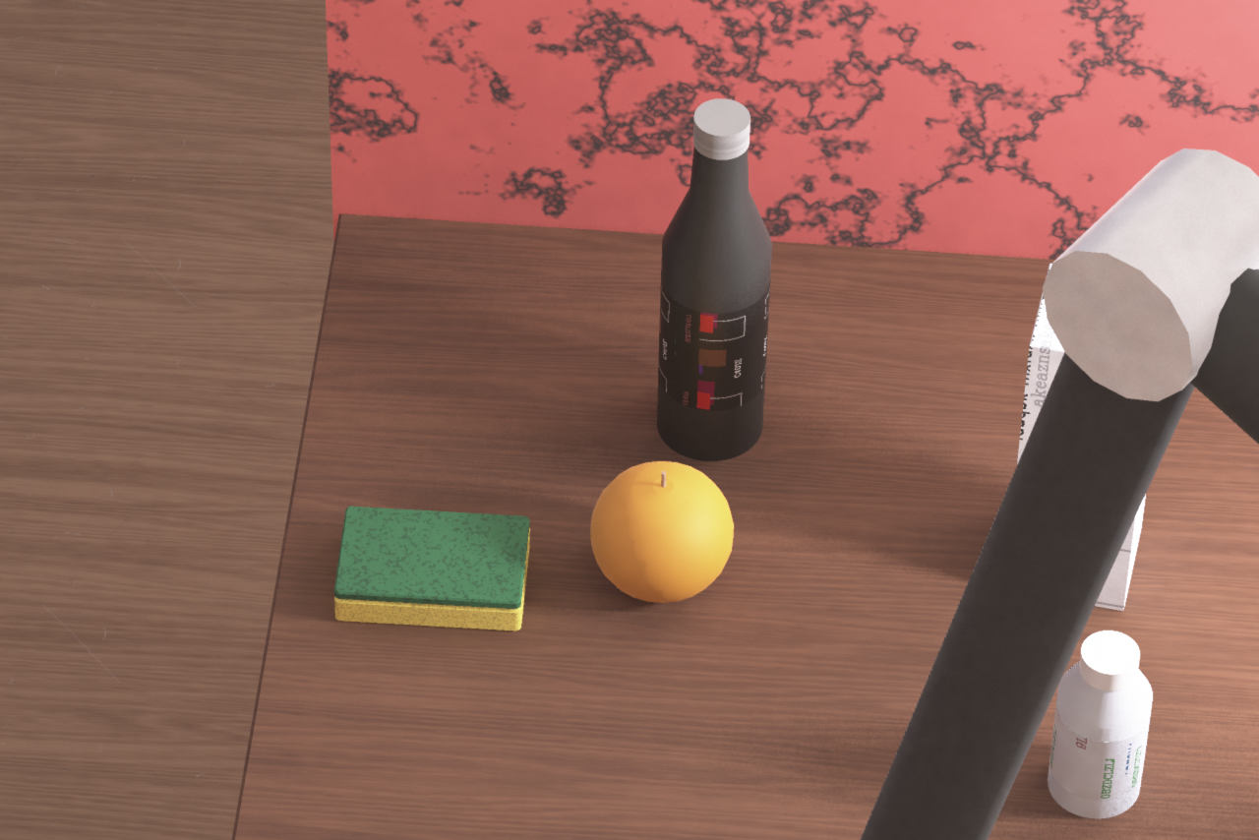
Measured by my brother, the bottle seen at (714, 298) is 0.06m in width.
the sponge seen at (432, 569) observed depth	2.72m
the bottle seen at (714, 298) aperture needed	0.06m
